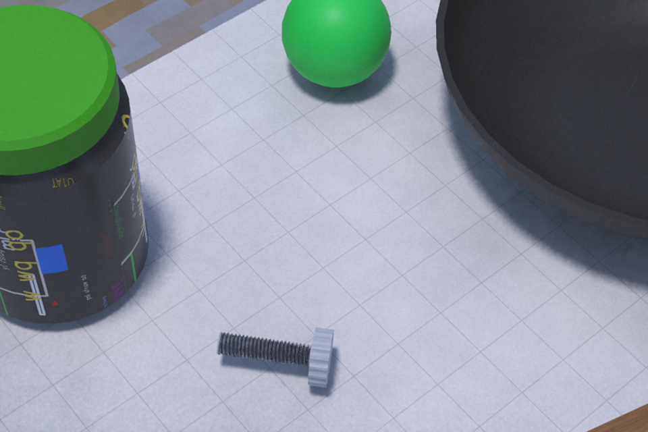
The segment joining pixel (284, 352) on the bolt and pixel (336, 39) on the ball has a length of 12.4 centimetres.
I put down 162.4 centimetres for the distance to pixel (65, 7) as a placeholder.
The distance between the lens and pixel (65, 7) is 168.5 centimetres.
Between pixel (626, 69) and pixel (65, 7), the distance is 130.7 centimetres.
